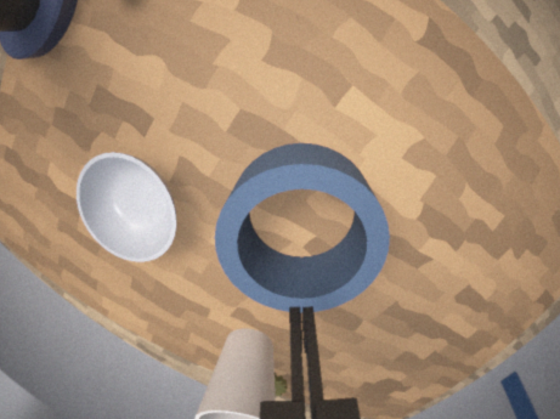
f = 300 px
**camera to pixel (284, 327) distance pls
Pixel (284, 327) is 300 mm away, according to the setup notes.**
300 mm

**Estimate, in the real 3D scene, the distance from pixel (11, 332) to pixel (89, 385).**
935 mm

